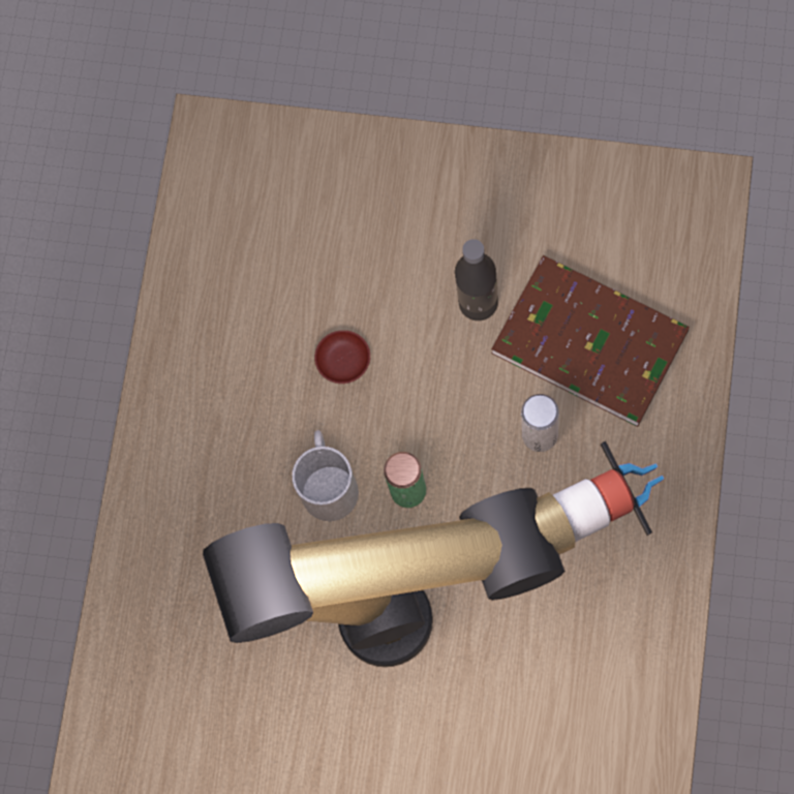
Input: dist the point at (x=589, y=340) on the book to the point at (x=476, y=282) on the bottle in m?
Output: About 0.22 m apart.
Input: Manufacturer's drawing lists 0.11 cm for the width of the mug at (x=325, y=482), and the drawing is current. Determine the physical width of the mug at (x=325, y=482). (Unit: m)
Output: About 0.11 m, going by the photo. Is 0.11 cm a typo?
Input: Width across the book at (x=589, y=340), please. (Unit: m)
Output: I'd estimate 0.17 m.
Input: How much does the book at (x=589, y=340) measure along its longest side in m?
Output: Somewhere around 0.25 m.
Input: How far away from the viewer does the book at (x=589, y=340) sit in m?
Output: Around 2.95 m.
